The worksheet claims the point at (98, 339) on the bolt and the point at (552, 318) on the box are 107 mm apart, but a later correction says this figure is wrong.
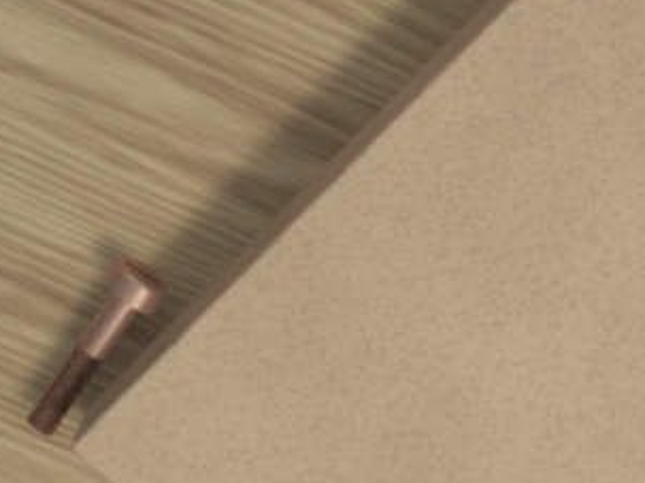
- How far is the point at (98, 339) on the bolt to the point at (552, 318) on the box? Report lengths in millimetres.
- approx 136 mm
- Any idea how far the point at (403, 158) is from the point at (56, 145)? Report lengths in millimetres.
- Approximately 109 mm.
